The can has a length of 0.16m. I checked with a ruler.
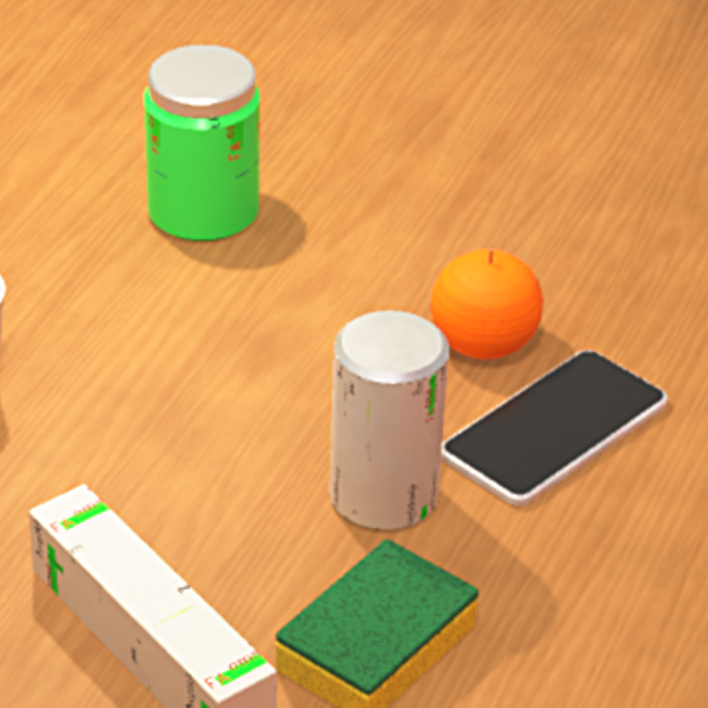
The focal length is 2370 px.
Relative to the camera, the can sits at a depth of 1.65m.
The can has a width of 0.08m.
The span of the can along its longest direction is 0.16m.
